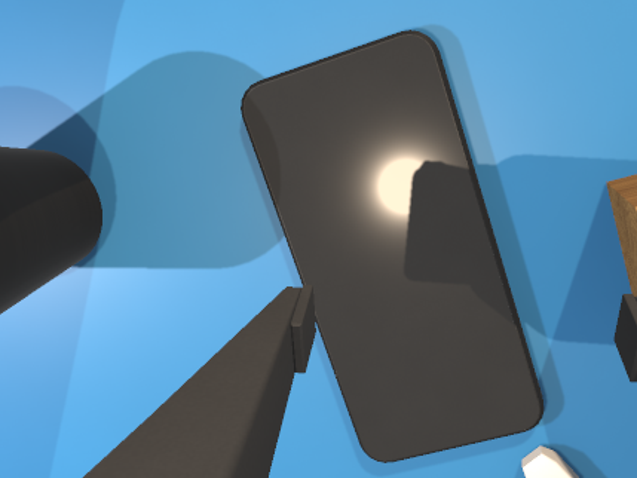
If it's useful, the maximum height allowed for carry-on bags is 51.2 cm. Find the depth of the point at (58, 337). About 31.2 cm
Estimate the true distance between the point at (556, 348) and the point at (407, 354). About 5.8 cm
